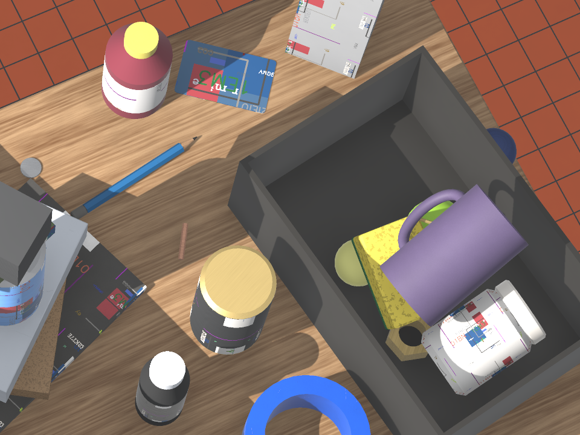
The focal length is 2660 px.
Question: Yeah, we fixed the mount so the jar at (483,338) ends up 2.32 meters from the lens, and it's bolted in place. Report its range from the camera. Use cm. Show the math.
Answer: Depth: about 232.0 cm (your figure)
There's nothing to calculate: the depth is 232.0 cm.
